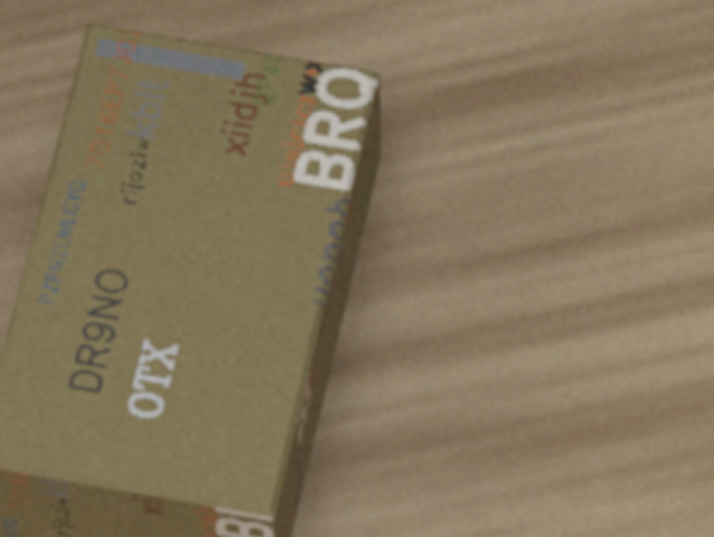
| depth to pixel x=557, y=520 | 1046 millimeters. |
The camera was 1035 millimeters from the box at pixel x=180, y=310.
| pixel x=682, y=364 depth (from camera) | 1058 millimeters. |
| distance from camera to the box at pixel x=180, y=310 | 1035 millimeters. |
